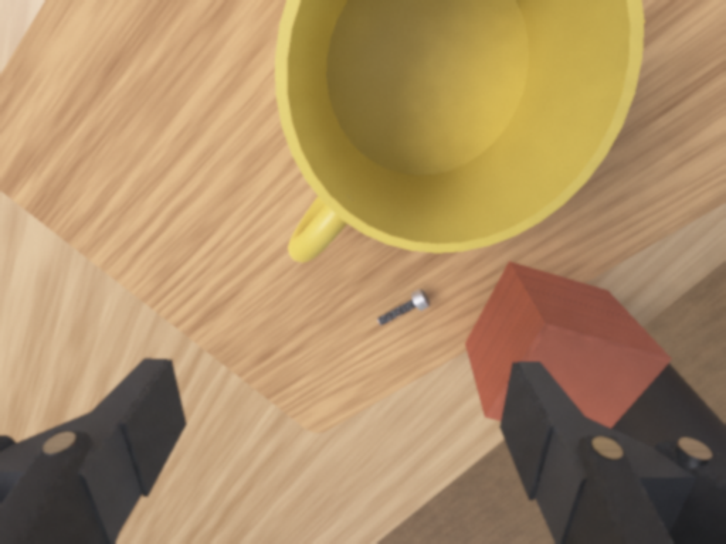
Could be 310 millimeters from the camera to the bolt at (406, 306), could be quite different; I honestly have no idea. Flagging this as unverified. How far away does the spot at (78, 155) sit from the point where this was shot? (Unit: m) about 0.199m
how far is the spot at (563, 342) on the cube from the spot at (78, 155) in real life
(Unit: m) about 0.243m
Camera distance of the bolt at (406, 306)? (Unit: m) about 0.223m
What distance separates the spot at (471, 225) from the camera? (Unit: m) about 0.131m
